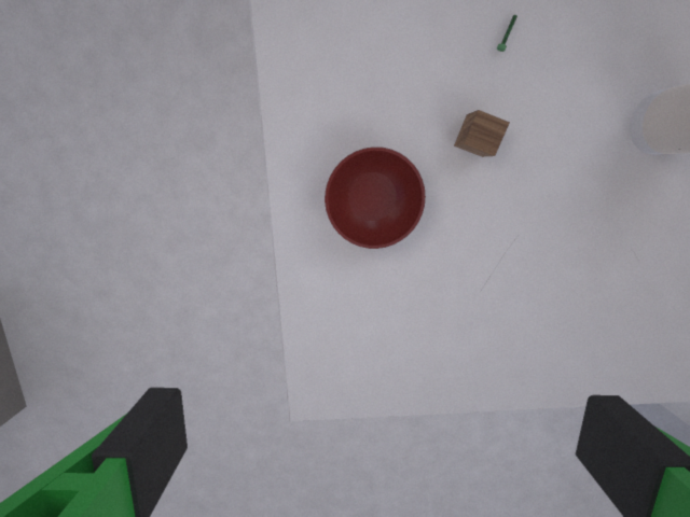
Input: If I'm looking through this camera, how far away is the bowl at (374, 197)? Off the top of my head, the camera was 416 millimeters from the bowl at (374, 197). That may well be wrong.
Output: 349 millimeters
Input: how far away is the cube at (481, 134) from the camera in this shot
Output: 312 millimeters
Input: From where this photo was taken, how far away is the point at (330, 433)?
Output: 1524 millimeters
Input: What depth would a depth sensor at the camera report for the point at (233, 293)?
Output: 1364 millimeters
